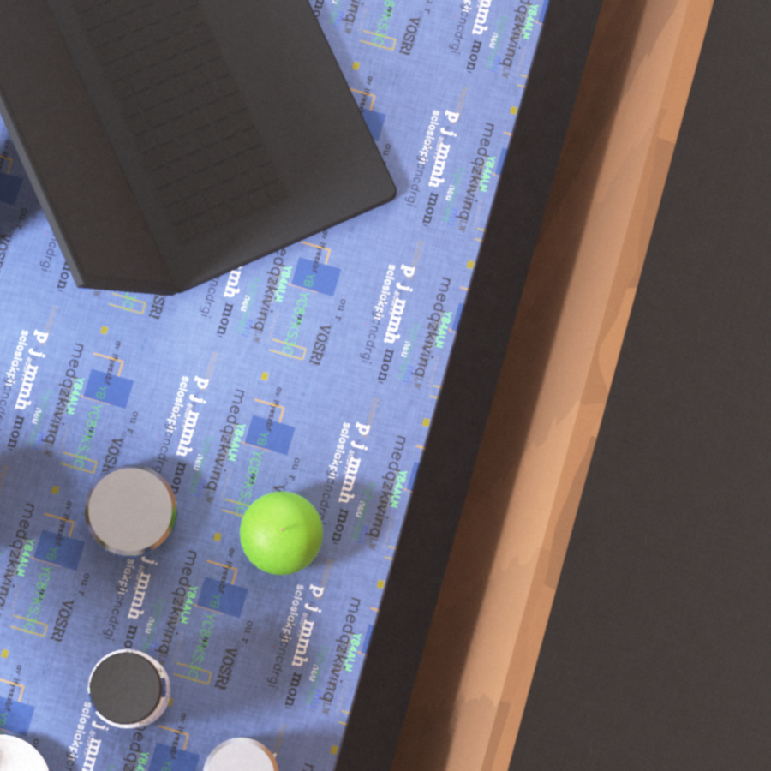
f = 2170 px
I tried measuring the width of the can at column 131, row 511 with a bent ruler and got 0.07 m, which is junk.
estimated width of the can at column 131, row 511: 0.08 m
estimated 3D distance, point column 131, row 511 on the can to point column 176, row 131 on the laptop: 0.37 m
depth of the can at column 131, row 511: 2 m
